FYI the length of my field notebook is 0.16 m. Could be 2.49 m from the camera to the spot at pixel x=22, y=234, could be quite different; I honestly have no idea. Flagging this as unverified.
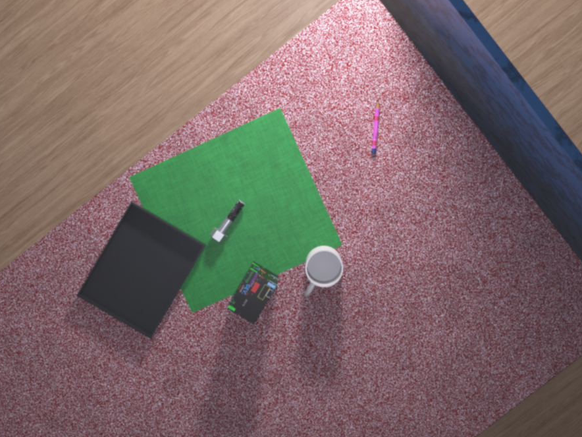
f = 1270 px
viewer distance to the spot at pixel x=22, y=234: 3.42 m
